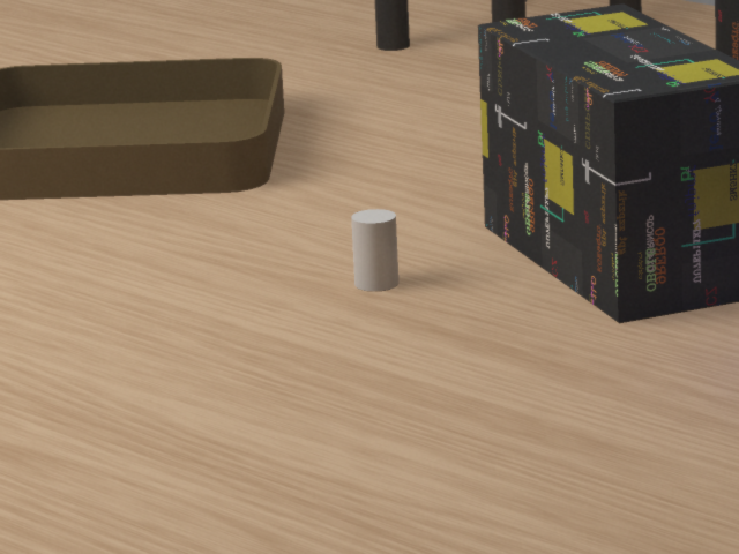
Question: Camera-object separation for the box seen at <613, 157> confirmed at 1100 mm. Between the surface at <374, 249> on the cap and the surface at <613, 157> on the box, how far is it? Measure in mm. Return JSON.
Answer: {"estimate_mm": 113}

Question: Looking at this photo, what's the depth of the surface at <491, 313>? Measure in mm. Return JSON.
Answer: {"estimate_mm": 1139}

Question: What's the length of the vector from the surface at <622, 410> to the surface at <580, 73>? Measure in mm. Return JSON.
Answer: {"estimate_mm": 154}

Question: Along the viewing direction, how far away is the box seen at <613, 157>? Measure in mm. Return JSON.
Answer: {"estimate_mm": 1100}

